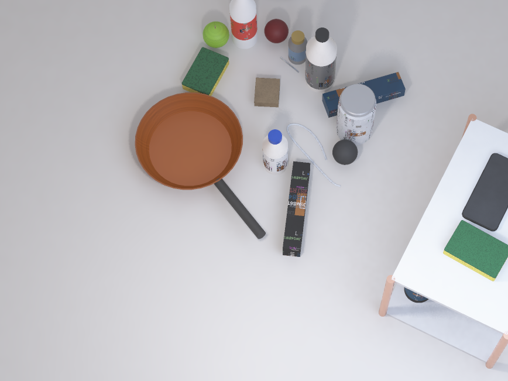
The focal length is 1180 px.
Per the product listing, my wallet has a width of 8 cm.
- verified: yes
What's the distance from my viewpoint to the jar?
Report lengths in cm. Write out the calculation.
True span ≈ 7.8 cm
Endpoints: (338, 112), (374, 115)
Apparent span = √((374 − 338)² + (115 − 112)²) = 36 px
Depth = focal length × true span ÷ apparent span = 1180 × 7.8 ÷ 36 = 255.7 cm
